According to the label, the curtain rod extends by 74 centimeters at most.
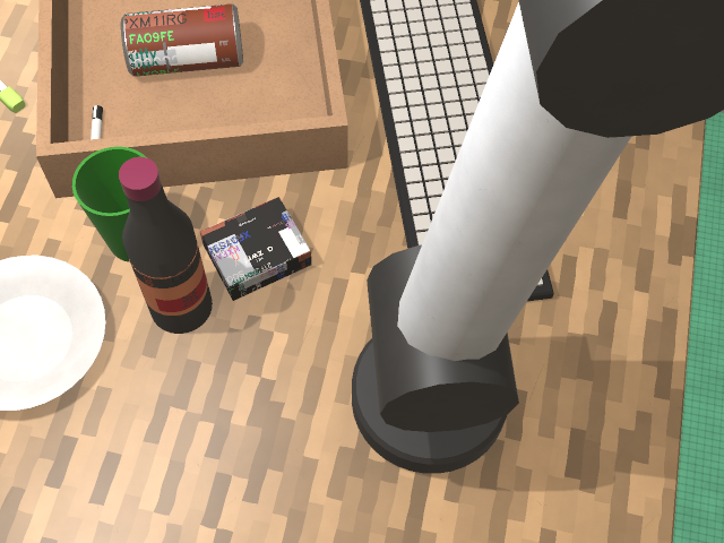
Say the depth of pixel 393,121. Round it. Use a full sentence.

Pixel 393,121 sits 108 centimeters from the camera.

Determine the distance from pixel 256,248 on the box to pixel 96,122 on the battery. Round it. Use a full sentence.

A straight line from pixel 256,248 on the box to pixel 96,122 on the battery would be 24 centimeters long.

